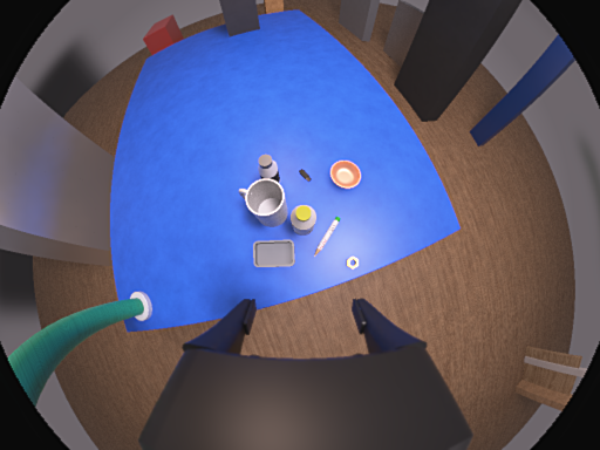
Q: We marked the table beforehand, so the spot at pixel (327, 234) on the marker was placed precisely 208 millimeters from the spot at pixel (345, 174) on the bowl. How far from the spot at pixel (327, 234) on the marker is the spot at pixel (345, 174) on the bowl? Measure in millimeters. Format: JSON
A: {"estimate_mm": 208}
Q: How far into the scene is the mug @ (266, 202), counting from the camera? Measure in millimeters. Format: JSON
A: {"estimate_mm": 593}
